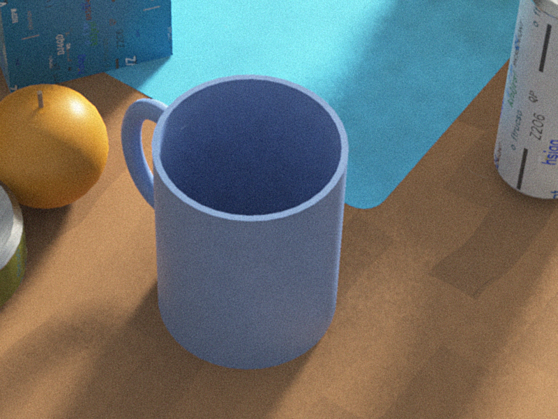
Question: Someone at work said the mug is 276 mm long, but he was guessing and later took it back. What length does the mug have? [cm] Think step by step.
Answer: Depth ≈ 87.1 cm
Edges: (219, 77), (285, 362)
Apparent span = sqrt((285 - 219)^2 + (362 - 77)^2) = 293 px
Focal length ≈ 1850 px
Physical span = depth * apparent span / focal length = 87.1 * 293 / 1850 = 13.8 cm
